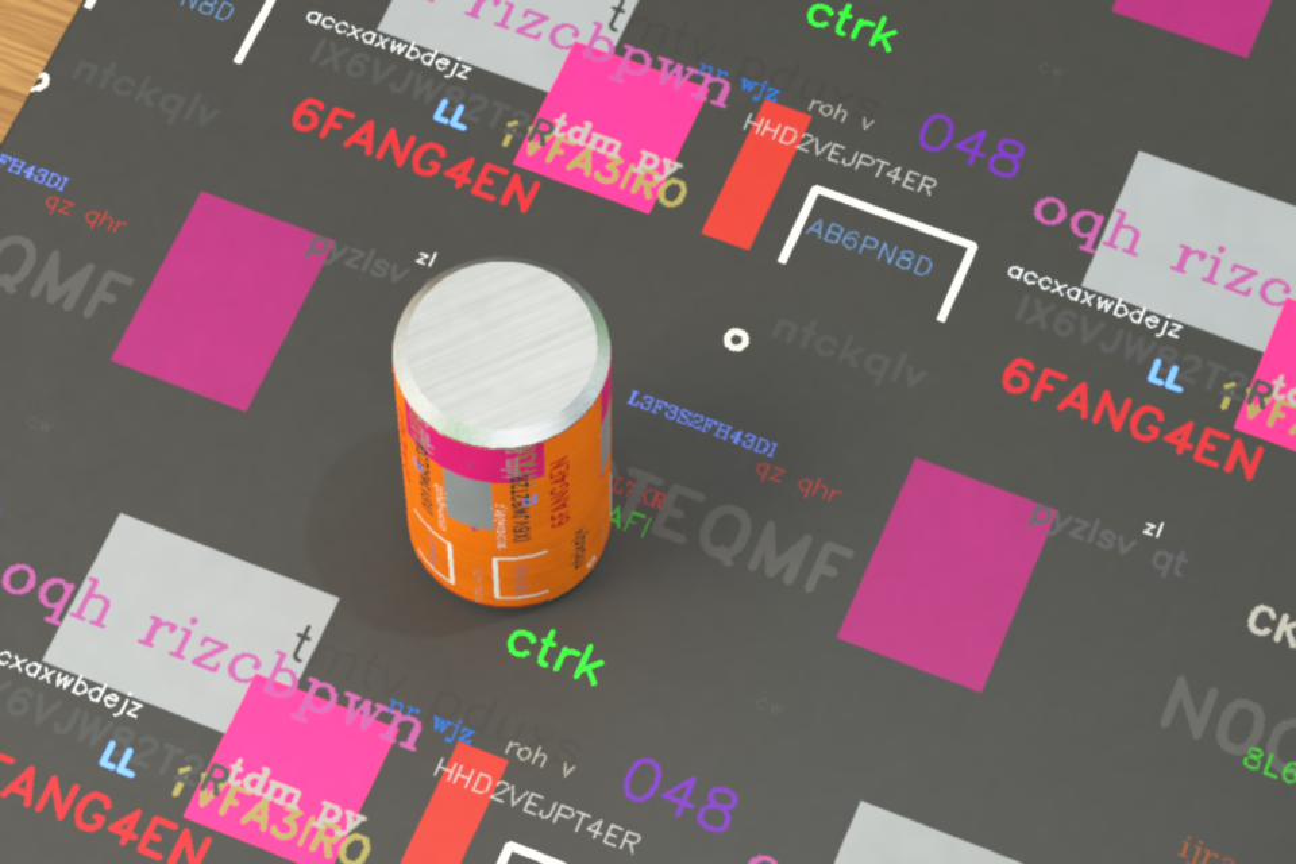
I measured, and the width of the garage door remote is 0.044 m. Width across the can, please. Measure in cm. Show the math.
Distance ≈ 132.4 cm
Edge pixels: (400, 432), (609, 432)
Size in the image = 609 − 400 = 209 px
Focal length ≈ 4320 px
Physical size = distance × size in the image / focal length = 132.4 × 209 / 4320 = 6.4 cm
